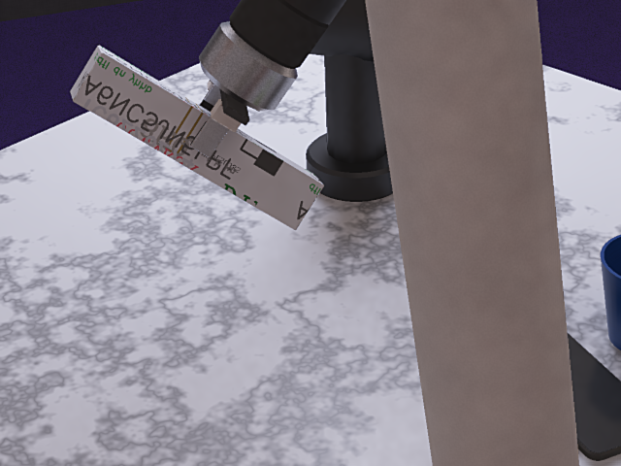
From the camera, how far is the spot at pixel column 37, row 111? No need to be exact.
3.76 meters
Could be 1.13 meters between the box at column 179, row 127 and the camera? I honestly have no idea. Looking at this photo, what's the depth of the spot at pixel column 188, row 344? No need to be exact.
1.24 meters
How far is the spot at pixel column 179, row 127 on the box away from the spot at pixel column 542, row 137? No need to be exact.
0.5 meters
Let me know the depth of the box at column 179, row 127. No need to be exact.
1.03 meters
